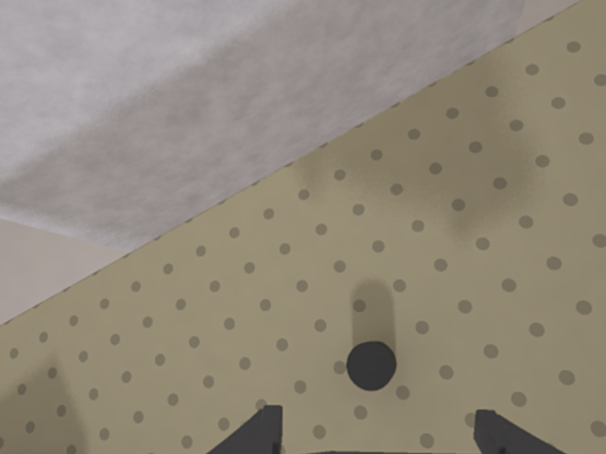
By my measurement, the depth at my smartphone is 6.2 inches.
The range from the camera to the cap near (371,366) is 8.5 inches.
